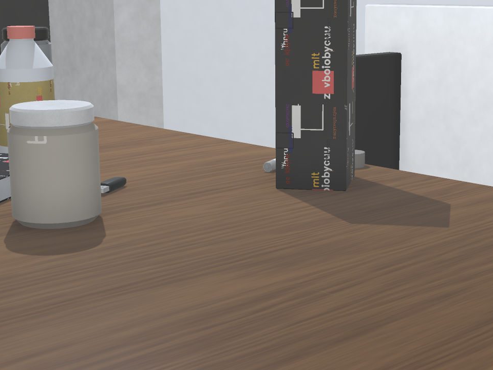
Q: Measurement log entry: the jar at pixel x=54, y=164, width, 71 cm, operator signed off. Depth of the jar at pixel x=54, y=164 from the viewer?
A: 772 mm
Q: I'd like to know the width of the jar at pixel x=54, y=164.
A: It looks closer to 71 mm, so I'd double-check that 71 cm.
